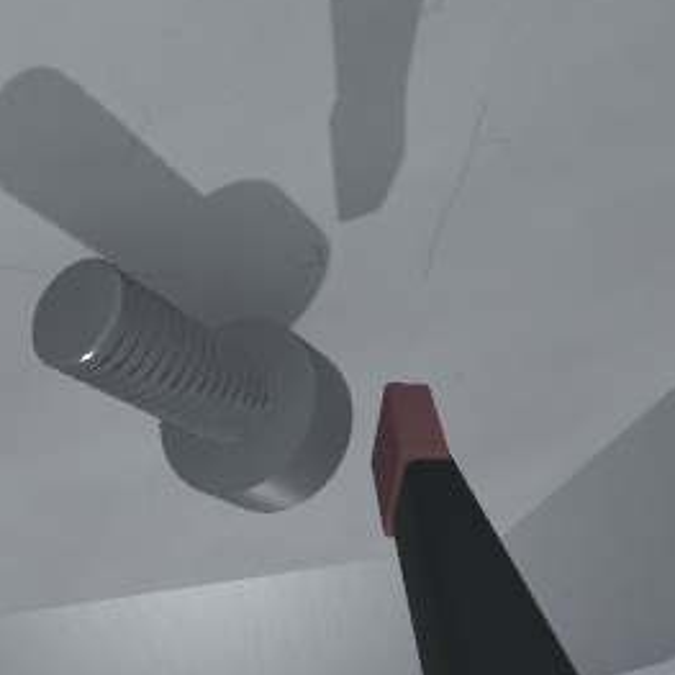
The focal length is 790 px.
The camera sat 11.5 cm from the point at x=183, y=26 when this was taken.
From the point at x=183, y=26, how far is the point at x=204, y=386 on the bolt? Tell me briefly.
6.4 cm
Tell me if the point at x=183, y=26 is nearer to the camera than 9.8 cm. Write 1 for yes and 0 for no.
0
